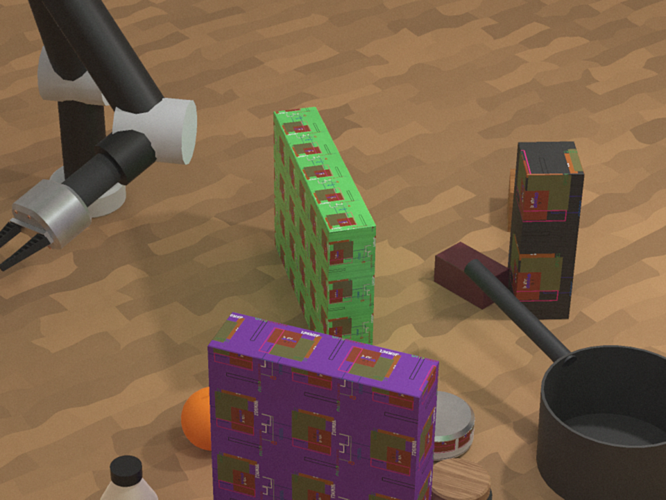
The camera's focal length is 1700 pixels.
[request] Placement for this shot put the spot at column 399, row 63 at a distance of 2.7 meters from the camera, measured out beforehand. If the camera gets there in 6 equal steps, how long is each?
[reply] That would be 0.45 meters.
